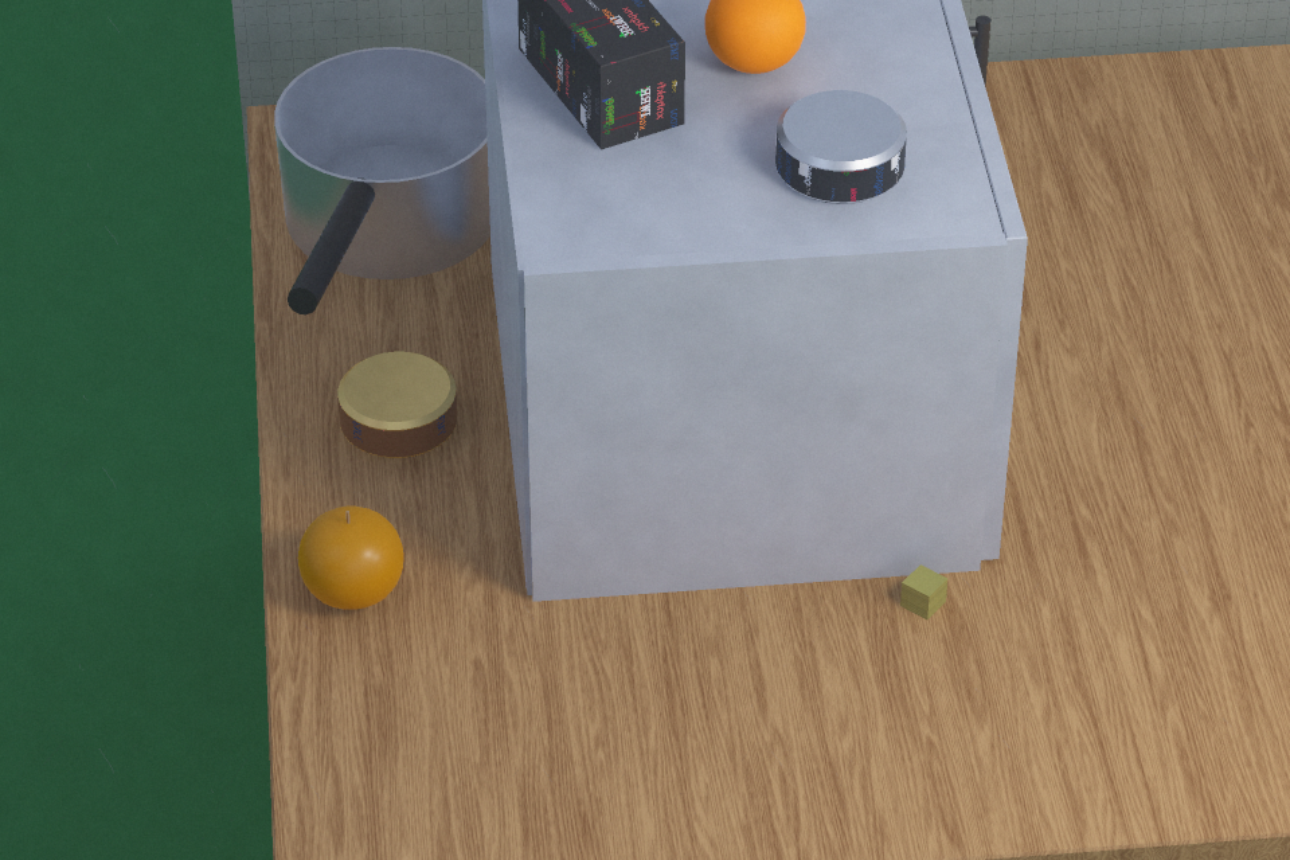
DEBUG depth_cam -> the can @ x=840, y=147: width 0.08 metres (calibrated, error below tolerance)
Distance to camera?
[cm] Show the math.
True size ≈ 8.0 cm, as given
Endpoints: (776, 147), (905, 147)
Size in the image = 905 − 776 = 129 px
Focal length ≈ 3730 px
Depth = focal length × true size ÷ size in the image = 3730 × 8.0 ÷ 129 = 231.3 cm
